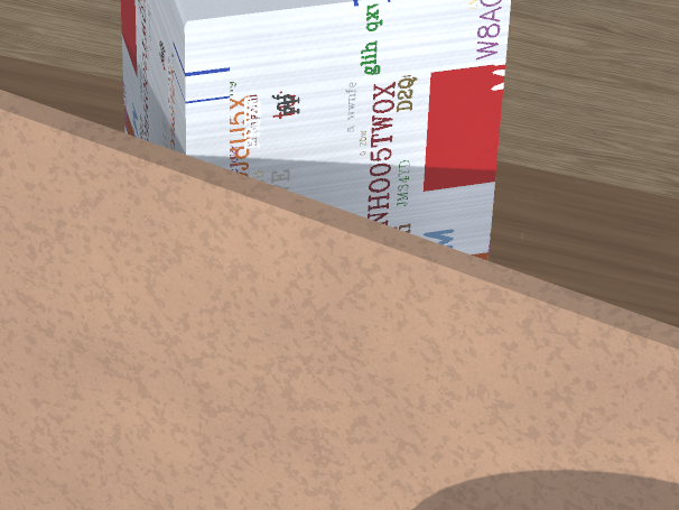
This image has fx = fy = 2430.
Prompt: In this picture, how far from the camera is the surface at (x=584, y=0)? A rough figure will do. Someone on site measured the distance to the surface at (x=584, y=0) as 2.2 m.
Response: 2.2 m.

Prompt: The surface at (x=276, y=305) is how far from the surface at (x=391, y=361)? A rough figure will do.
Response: Straight line: 0.03 m.

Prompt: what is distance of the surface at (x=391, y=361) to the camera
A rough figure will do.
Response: Depth: 0.5 m.

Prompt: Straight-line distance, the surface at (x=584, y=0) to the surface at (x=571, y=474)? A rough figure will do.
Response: I get 1.74 m.

